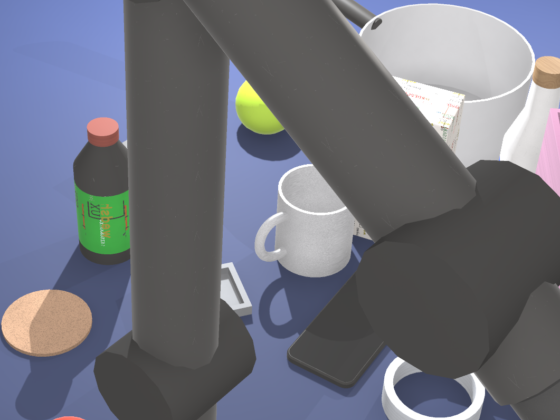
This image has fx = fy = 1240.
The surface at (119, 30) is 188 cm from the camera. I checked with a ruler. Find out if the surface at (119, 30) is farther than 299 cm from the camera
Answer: No.
